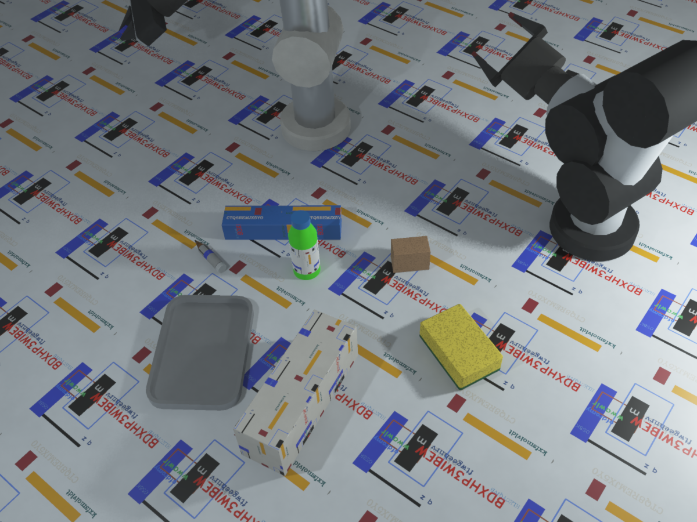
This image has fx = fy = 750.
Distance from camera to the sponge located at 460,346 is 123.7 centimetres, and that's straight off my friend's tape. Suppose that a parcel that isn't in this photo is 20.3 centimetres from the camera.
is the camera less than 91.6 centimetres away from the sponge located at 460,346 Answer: Nope
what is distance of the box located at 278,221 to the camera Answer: 143.2 centimetres
